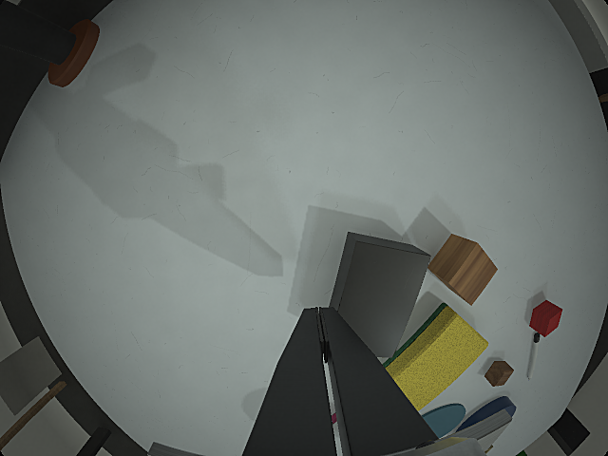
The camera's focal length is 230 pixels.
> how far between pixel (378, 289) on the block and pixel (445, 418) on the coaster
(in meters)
roughly 0.256 m
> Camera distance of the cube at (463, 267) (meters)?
The depth is 0.128 m.
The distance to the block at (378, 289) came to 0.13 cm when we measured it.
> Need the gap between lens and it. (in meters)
I think there's been a mix-up: it looks like 0.134 m, not 0.13 cm.
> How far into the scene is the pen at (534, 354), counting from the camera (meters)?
Its depth is about 0.173 m.
